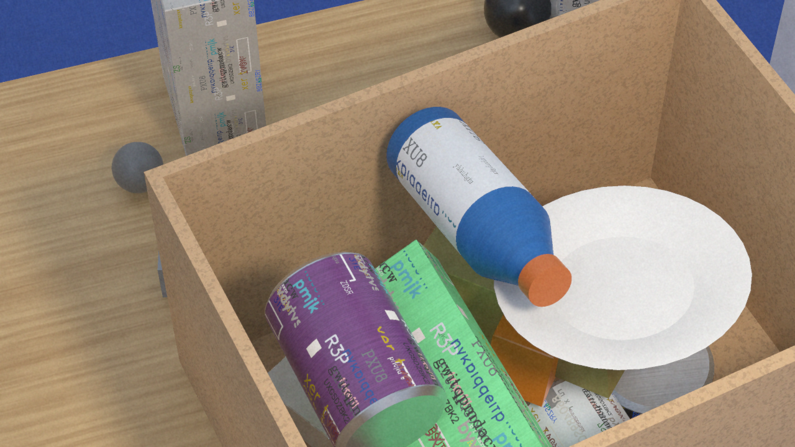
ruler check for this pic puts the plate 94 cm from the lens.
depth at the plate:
94 cm
